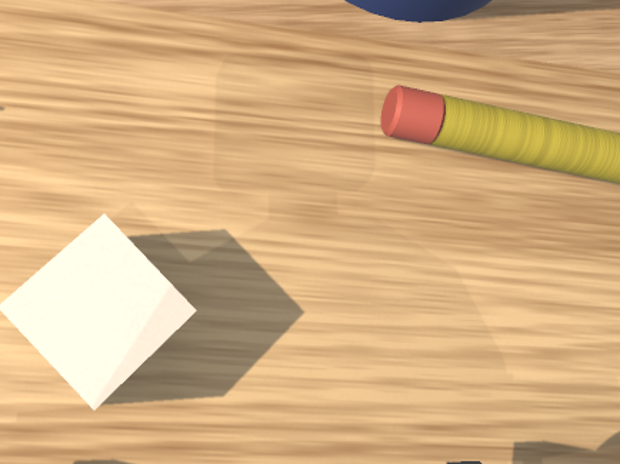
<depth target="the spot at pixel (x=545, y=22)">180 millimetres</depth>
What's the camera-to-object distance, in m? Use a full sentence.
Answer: The depth of the spot at pixel (x=545, y=22) is 0.18 m.
